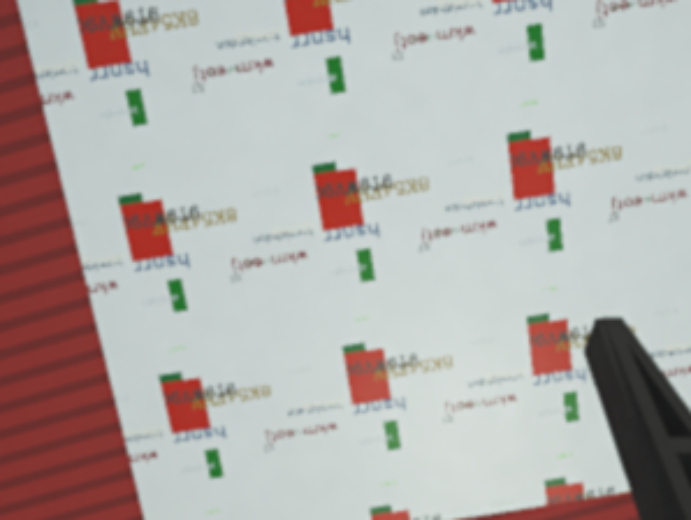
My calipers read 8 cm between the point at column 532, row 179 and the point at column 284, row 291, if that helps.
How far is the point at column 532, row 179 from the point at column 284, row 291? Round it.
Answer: 8 cm
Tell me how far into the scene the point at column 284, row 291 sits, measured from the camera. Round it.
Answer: about 23 cm
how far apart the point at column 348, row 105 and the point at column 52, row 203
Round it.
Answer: about 9 cm
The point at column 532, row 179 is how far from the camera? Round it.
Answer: about 22 cm
